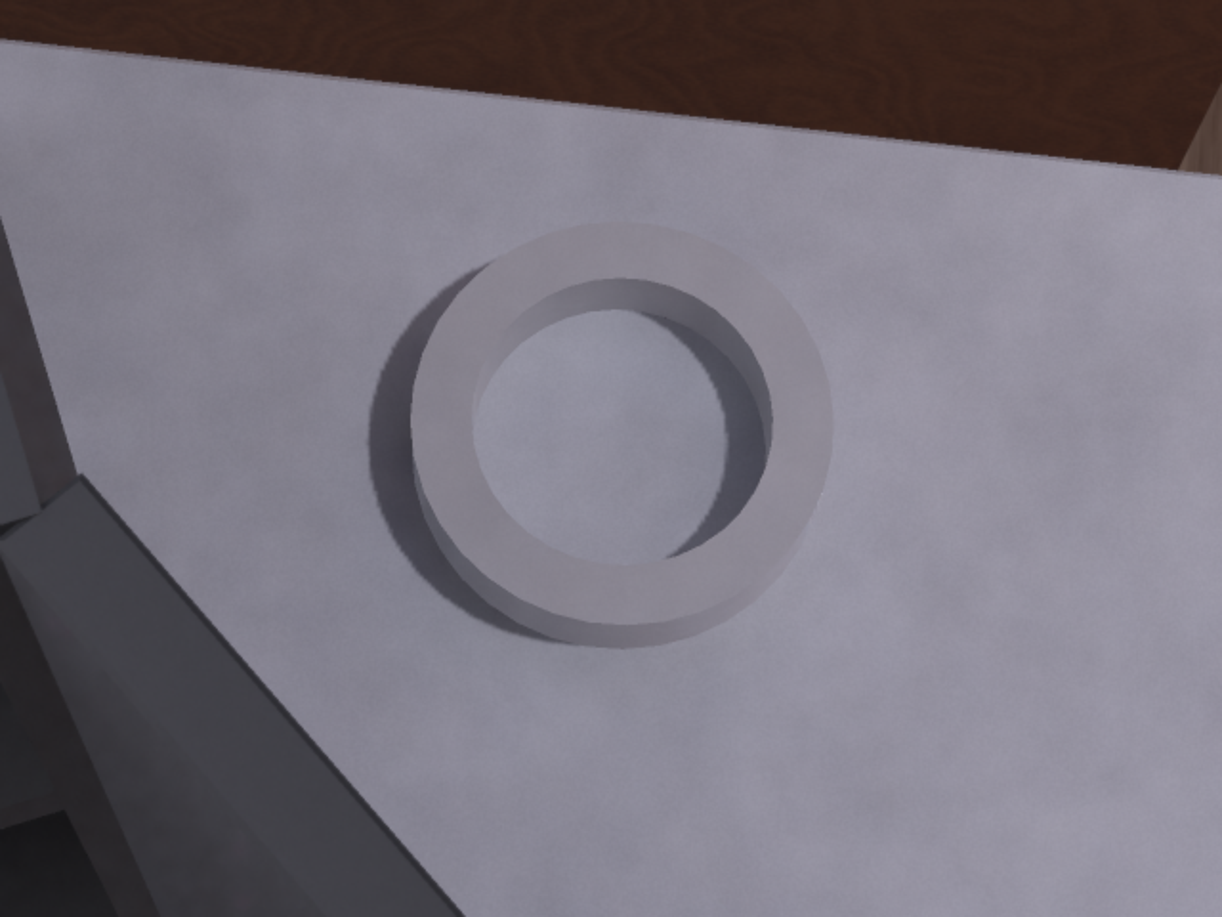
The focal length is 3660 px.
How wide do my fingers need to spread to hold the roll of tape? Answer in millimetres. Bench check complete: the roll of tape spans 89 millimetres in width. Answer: 89 millimetres wide.
